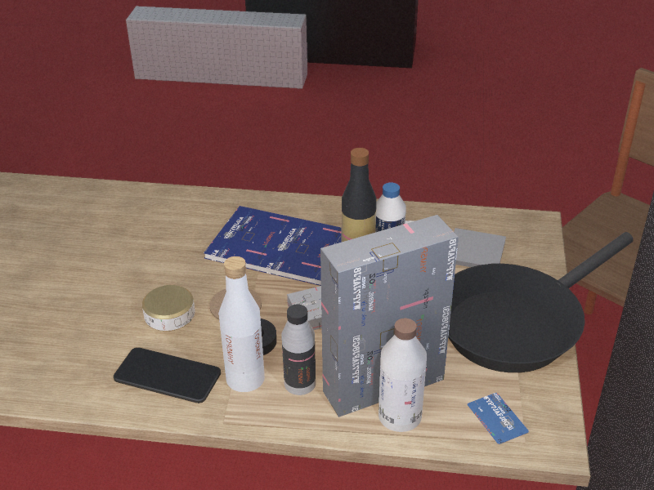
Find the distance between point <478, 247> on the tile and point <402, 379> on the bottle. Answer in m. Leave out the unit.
0.46
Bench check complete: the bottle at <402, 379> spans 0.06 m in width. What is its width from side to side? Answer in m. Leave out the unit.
0.06
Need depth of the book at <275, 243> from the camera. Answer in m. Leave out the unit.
1.61
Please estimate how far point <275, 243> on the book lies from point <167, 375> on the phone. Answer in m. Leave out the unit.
0.35
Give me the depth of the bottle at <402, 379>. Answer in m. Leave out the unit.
1.22
